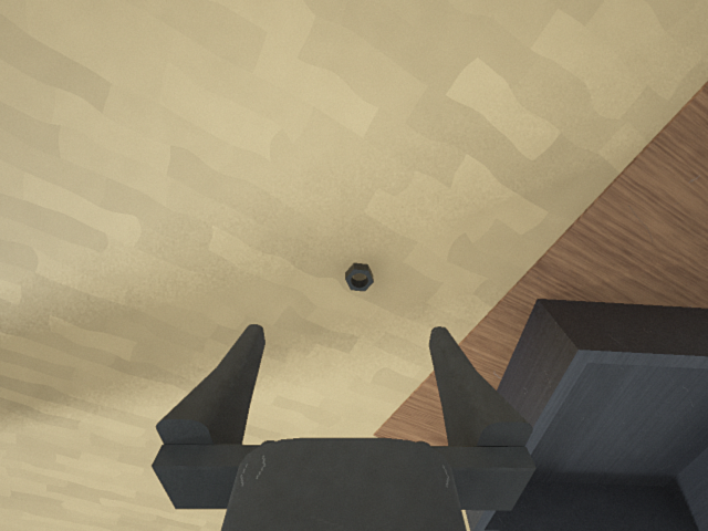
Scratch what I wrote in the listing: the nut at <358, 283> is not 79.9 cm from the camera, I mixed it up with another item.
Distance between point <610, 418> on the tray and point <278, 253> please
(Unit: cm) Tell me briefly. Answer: They're about 25.1 cm apart.
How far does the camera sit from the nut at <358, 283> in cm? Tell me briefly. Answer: I'd estimate 16.9 cm.
